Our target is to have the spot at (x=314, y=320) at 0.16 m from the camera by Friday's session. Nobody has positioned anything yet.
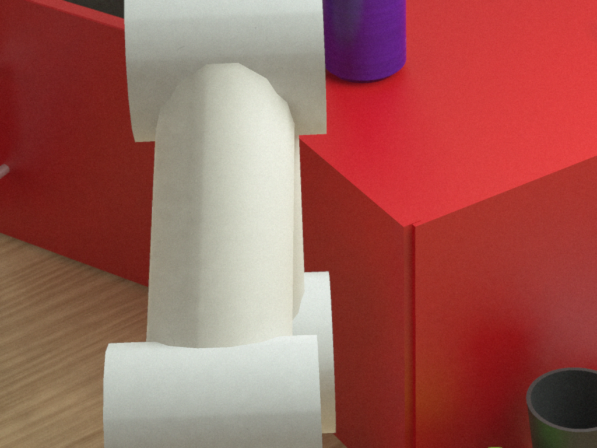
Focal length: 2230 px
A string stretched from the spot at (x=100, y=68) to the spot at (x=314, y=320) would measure 0.37 m.
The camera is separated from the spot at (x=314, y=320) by 1.42 m.
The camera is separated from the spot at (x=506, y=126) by 1.53 m.
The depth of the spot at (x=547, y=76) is 1.59 m.
